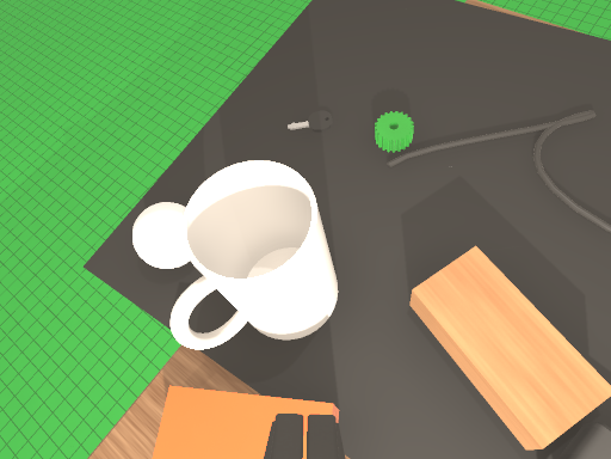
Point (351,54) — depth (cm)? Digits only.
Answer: 43.7
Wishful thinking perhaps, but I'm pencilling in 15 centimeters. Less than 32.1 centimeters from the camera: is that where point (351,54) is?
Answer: no
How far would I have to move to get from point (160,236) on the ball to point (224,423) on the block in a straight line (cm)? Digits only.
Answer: 13.5
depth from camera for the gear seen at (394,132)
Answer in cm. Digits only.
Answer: 36.9
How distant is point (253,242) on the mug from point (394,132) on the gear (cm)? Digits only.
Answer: 14.9
